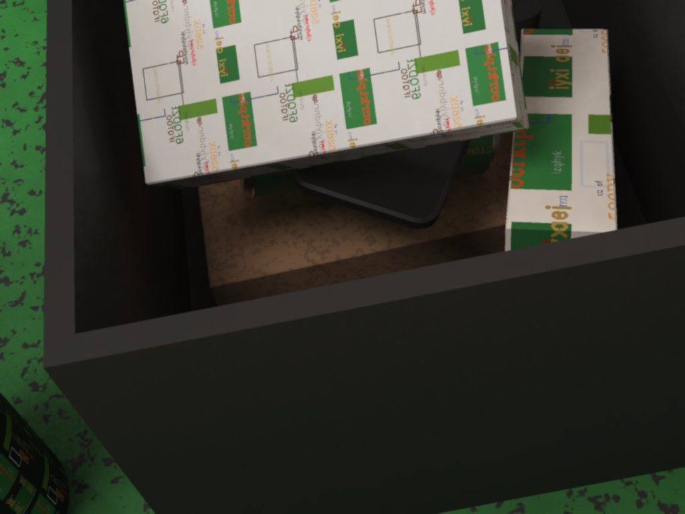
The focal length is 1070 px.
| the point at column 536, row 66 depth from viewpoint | 56 centimetres |
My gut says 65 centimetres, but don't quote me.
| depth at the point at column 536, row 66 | 56 centimetres |
